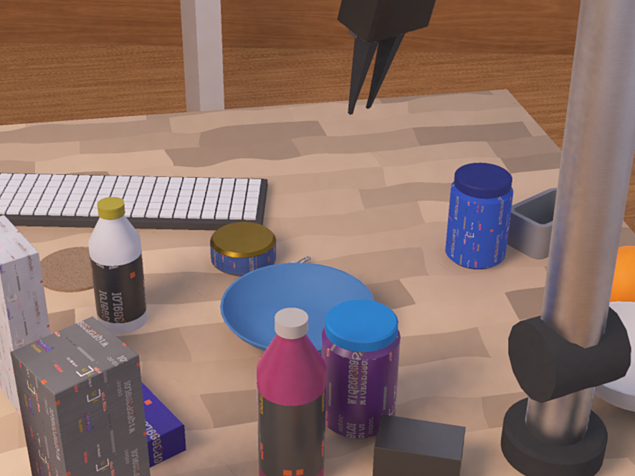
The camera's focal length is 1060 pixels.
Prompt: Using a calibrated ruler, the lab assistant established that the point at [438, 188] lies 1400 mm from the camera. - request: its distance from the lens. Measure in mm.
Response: 1400 millimetres

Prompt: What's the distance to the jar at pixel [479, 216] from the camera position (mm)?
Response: 1190 millimetres

